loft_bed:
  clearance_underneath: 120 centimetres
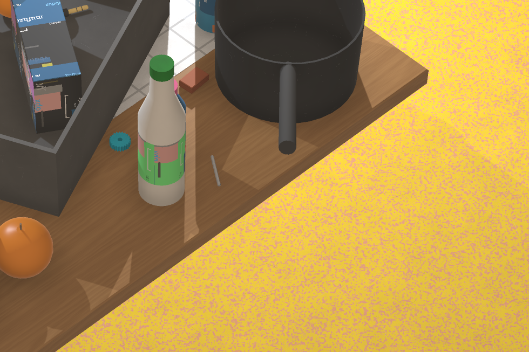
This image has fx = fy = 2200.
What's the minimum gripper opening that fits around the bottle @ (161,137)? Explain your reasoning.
Depth ≈ 275.2 cm
Opposite edges: (137, 130), (185, 130)
Size in the image = 185 − 137 = 48 px
Actual size = depth × size in the image / focal length = 275.2 × 48 / 2200 = 6.0 cm
